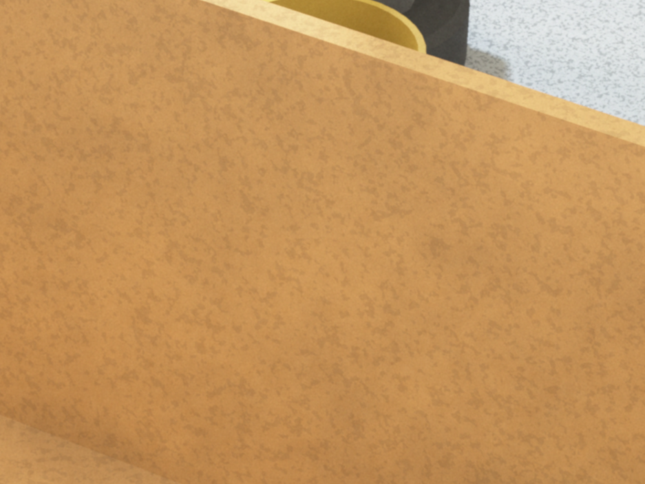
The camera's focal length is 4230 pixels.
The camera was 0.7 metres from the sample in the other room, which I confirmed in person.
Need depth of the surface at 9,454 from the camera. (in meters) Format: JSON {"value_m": 1.62}
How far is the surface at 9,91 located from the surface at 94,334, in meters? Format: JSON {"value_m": 0.1}
